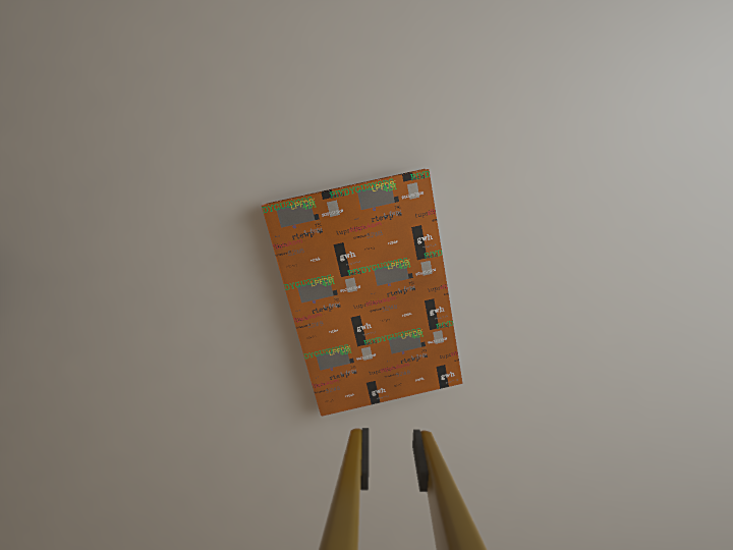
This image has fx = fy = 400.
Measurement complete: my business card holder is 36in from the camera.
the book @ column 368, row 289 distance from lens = 12.4in.
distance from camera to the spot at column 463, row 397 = 14.4in.
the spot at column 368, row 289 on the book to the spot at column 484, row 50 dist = 7.7in.
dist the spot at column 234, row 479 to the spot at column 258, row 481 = 0.8in.
